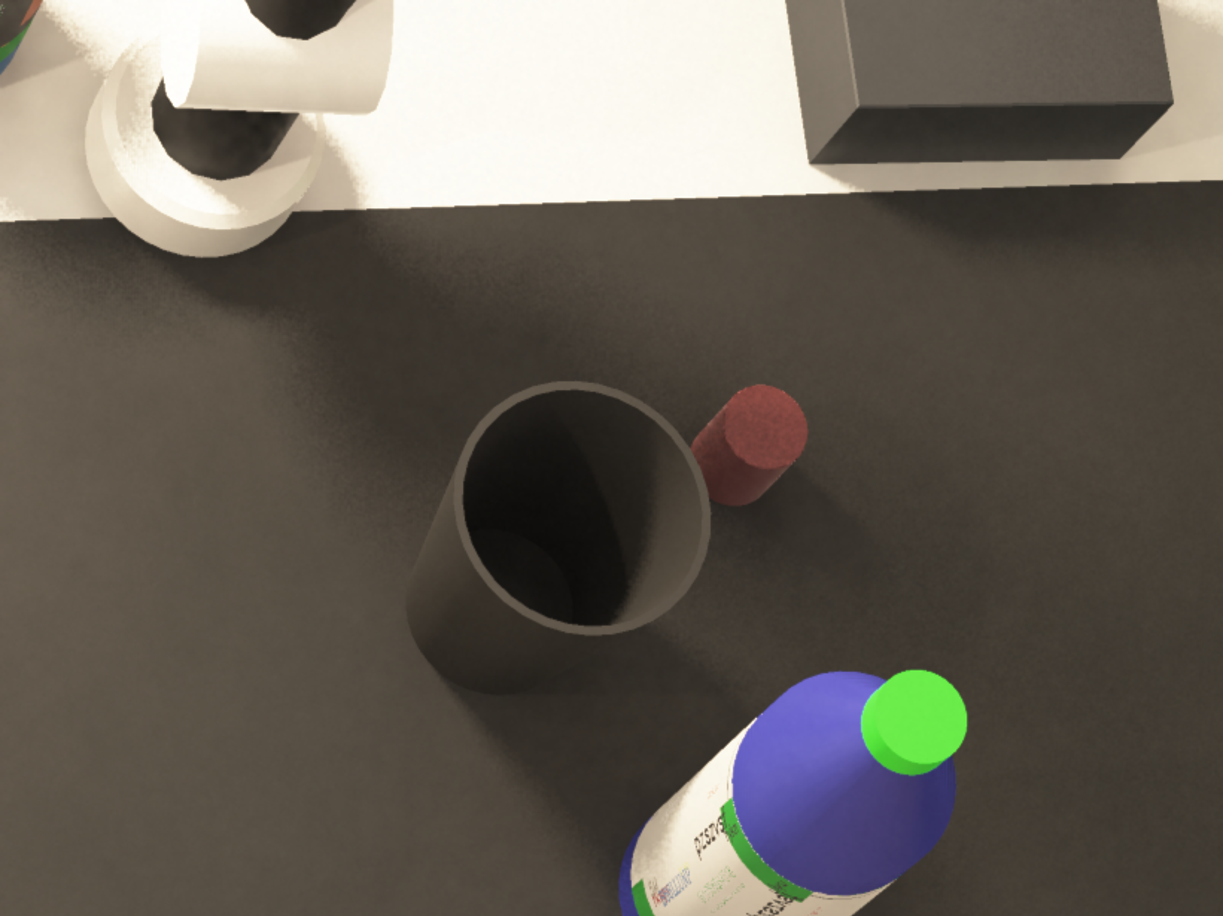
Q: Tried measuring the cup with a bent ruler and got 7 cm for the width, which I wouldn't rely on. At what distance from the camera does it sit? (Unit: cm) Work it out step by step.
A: Real span ≈ 8.3 cm
Opposite edges: (443, 497), (680, 597)
Span in pixels = sqrt((680 - 443)^2 + (597 - 497)^2) = 257 px
Focal length ≈ 6410 px
Distance from the camera = focal length * real span / span in pixels = 6410 * 8.3 / 257 = 207.0 cm
